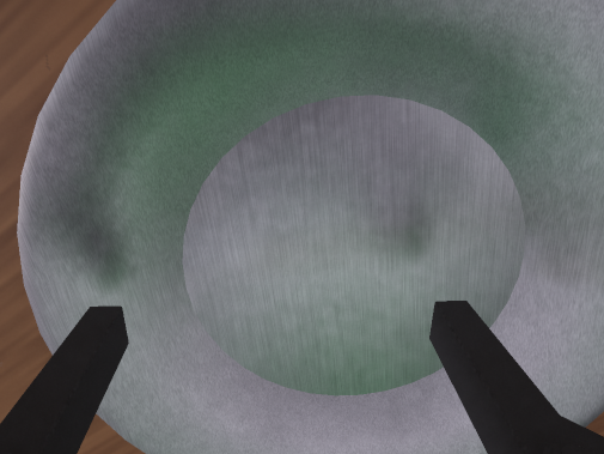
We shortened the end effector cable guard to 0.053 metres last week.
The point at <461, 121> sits 0.113 metres from the camera.
